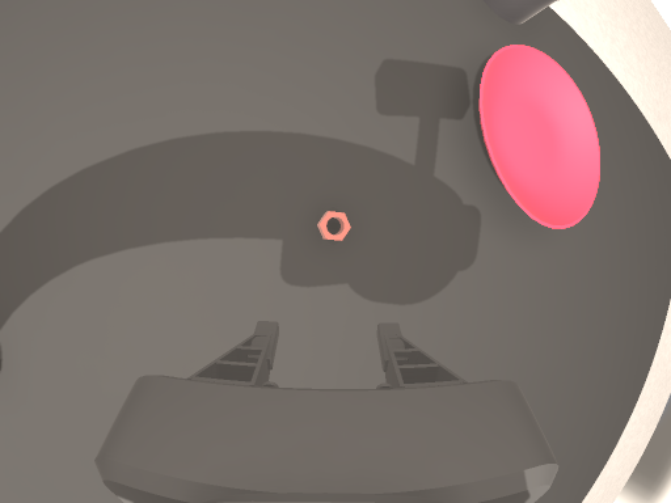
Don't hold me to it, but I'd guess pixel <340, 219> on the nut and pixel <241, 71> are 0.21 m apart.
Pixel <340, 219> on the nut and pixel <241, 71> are 0.133 m apart.
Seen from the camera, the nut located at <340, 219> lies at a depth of 0.227 m.
